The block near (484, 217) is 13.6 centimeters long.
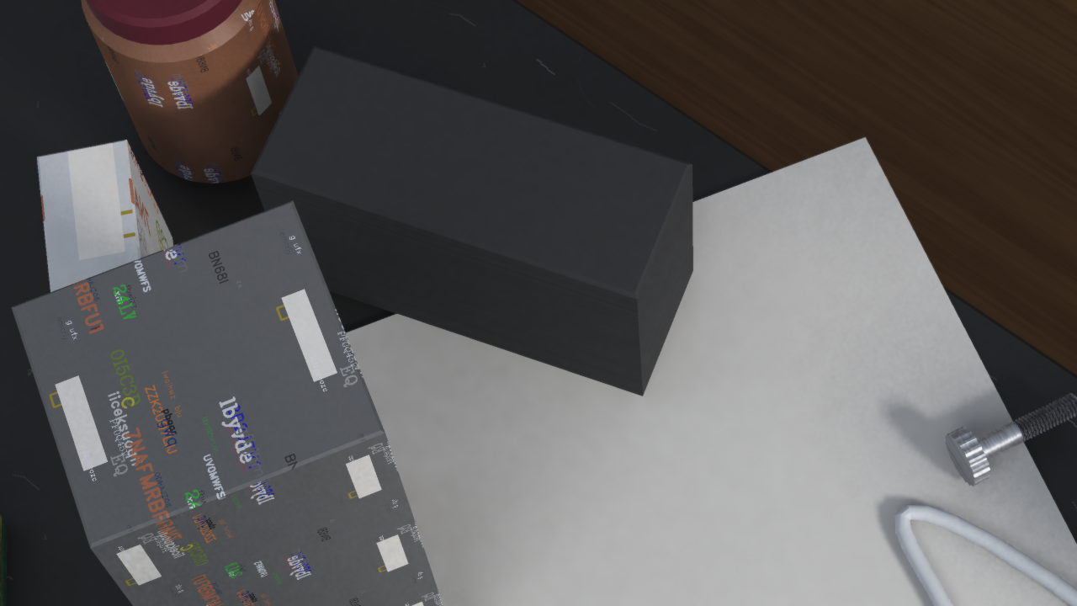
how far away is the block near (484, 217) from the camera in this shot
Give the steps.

Physical size ≈ 13.6 cm (as stated)
Endpoints: (264, 145), (685, 286)
Size in the image = √((685 − 264)² + (286 − 145)²) = 444 px
Focal length ≈ 2300 px
Depth = focal length × physical size ÷ size in the image = 2300 × 13.6 ÷ 444 = 70.5 cm
